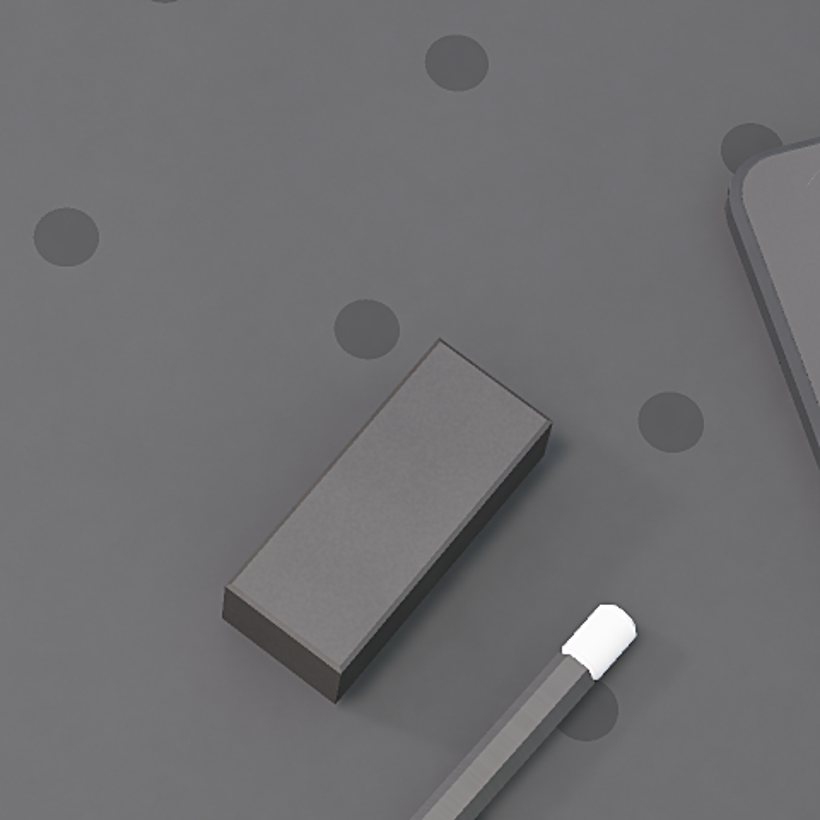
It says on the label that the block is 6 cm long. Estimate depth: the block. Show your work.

Actual span = 6.0 cm (your figure)
Opposite edges: (272, 655), (500, 382)
Span in pixels = √((500 − 272)² + (655 − 382)²) = 356 px
Focal length ≈ 4230 px
Depth = focal length × actual span / span in pixels = 4230 × 6.0 / 356 = 71.3 cm
